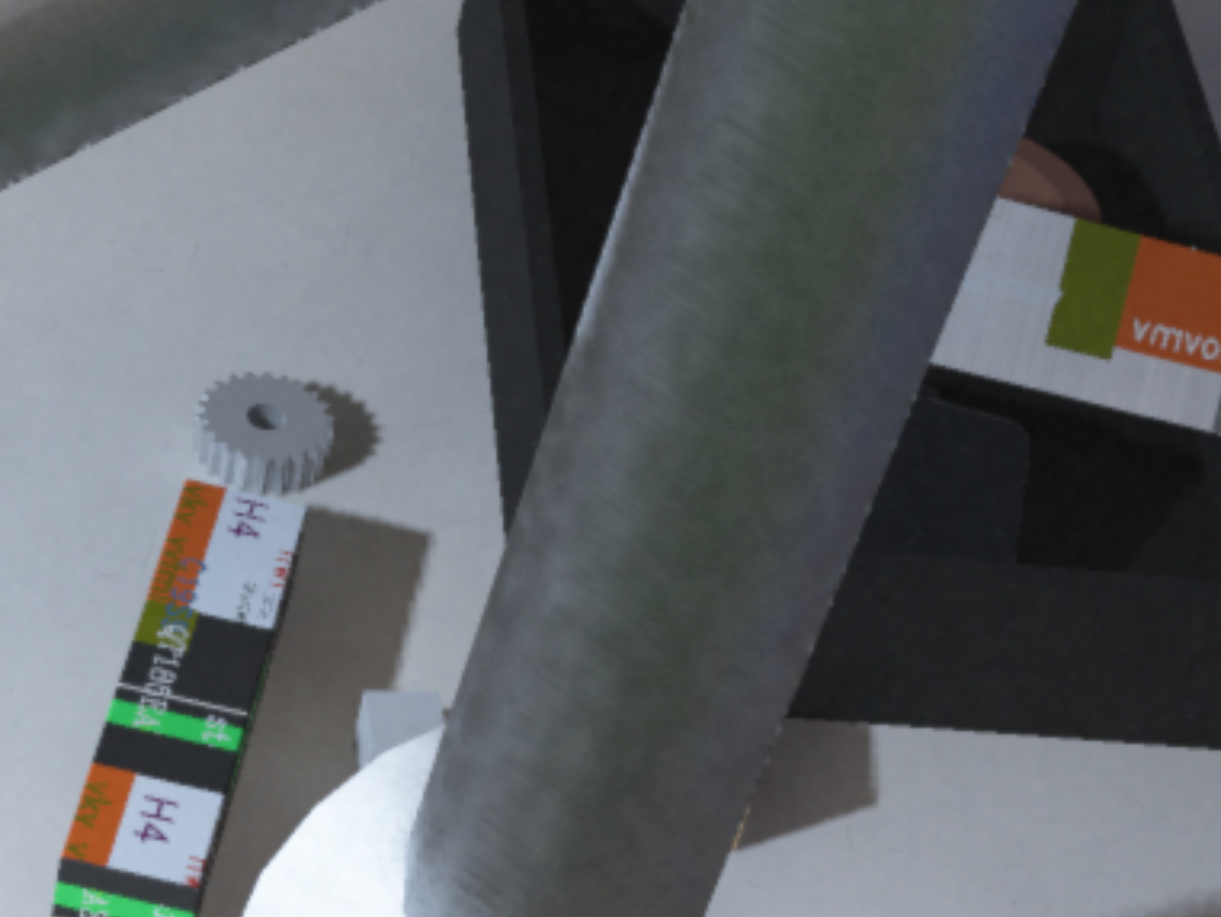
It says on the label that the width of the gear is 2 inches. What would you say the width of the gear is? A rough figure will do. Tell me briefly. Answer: 2 inches
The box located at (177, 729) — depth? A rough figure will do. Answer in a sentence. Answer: That's 50 inches.
